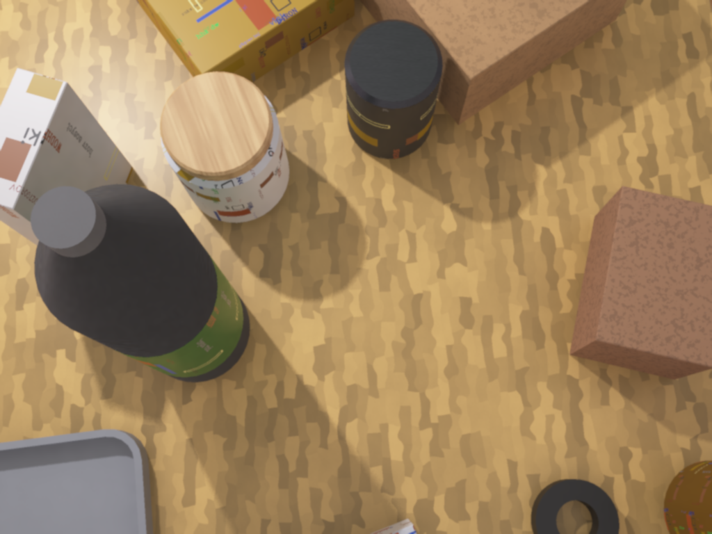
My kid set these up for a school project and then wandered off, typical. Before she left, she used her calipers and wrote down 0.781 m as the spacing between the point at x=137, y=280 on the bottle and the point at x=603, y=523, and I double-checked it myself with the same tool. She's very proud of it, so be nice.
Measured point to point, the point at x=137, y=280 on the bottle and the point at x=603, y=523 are 0.781 m apart.
